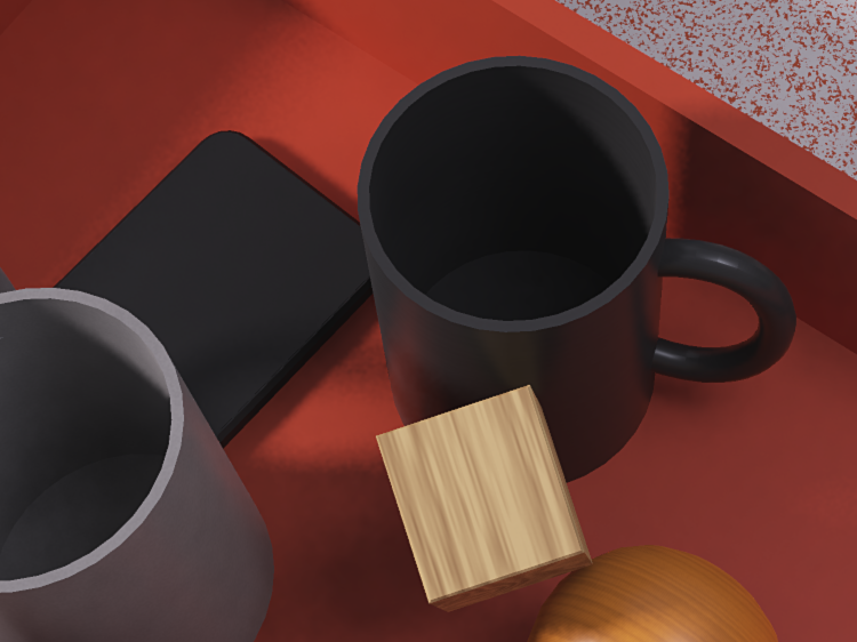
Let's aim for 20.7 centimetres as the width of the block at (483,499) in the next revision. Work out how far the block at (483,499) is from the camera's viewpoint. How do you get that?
Physical span ≈ 4.0 cm
Opposite edges: (405, 526), (562, 474)
Span in pixels = √((562 − 405)² + (526 − 474)²) = 165 px
Focal length ≈ 2290 px
Distance = focal length × physical span / span in pixels = 2290 × 4.0 / 165 = 55.5 cm
